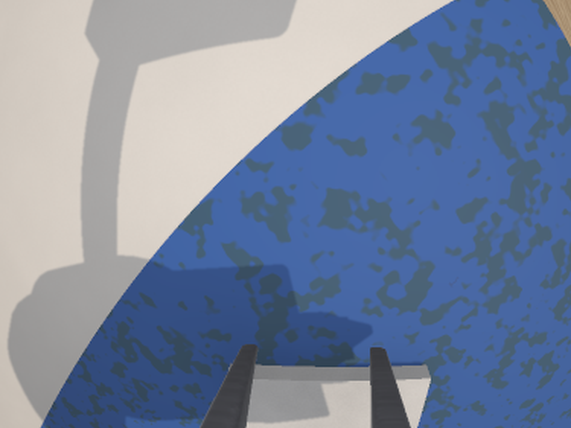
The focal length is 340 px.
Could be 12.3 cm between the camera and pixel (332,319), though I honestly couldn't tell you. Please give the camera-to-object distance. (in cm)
10.9
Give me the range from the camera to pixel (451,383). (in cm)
11.3
